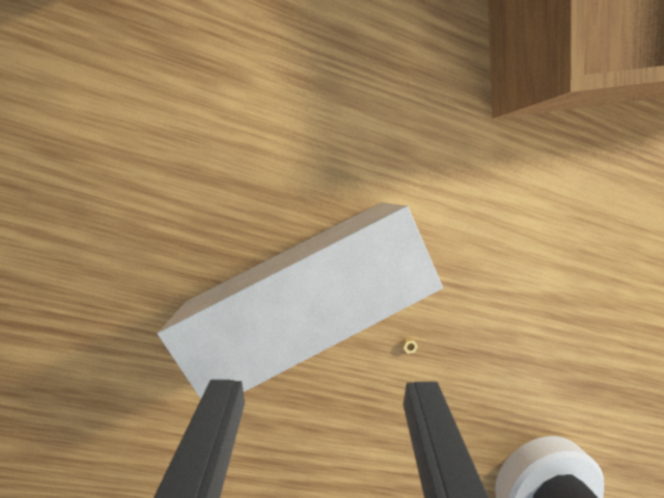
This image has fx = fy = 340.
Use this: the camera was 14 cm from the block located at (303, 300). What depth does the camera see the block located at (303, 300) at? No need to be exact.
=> 14 cm from the camera.
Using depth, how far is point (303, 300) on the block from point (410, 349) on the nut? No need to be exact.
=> I get 9 cm.
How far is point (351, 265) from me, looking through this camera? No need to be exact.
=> That's 14 cm.
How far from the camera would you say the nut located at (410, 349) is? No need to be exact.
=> It's 19 cm away.
